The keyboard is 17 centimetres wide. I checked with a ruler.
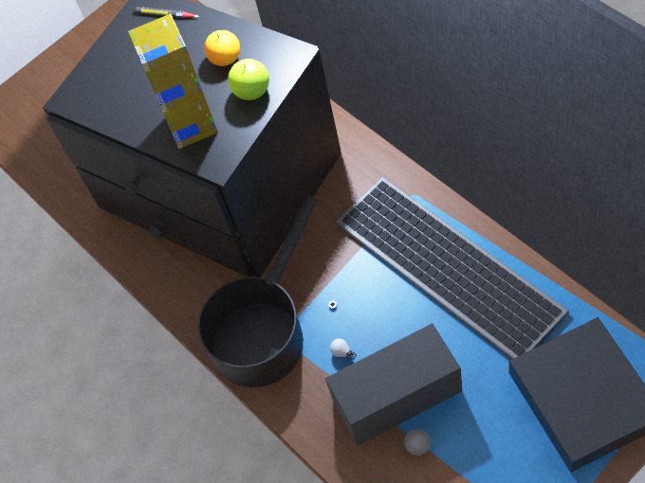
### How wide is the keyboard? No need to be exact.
Based on your figure, 17 centimetres.

